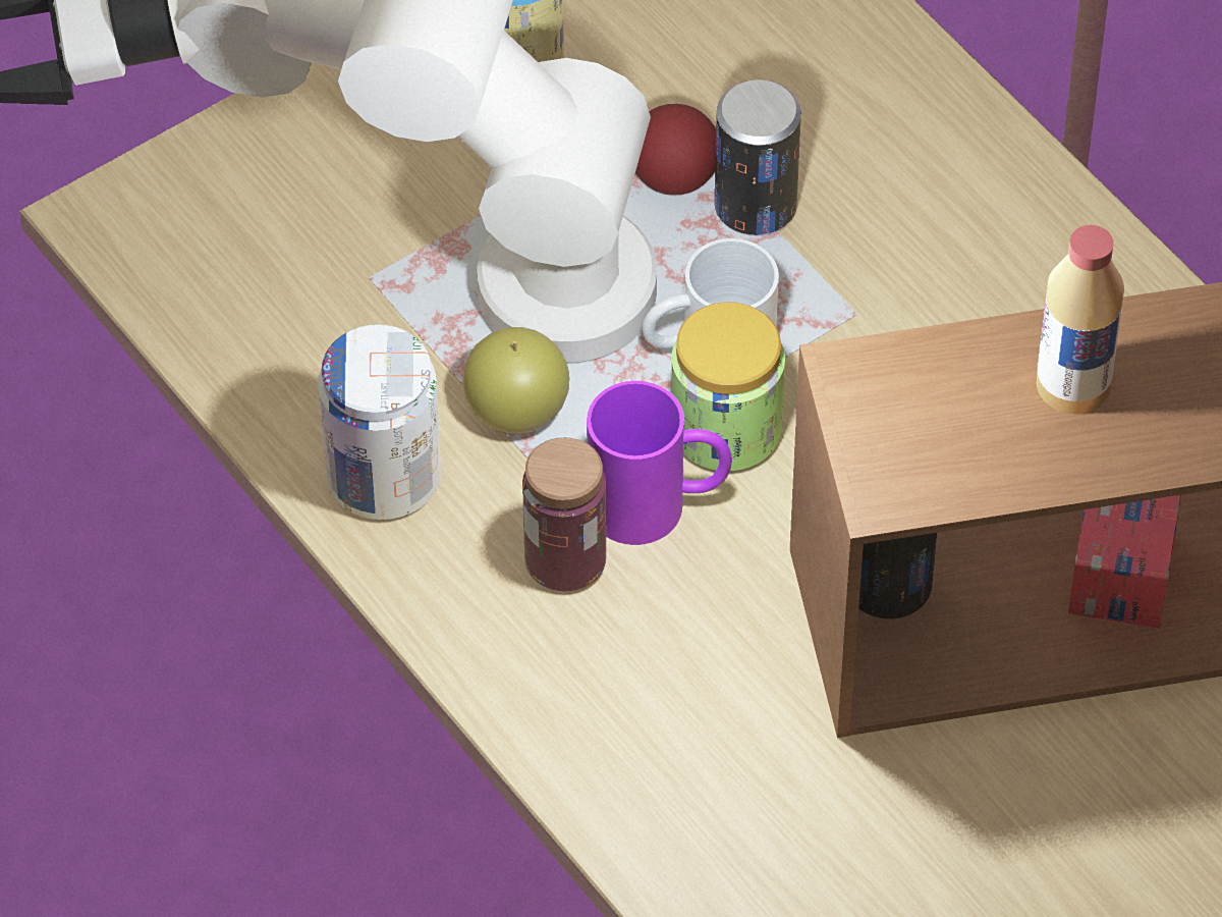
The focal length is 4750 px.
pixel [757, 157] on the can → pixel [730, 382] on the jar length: 0.7 feet
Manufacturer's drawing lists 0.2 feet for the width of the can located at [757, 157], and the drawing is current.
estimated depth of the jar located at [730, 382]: 11 feet
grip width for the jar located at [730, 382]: 0.3 feet
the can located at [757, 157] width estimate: 0.2 feet
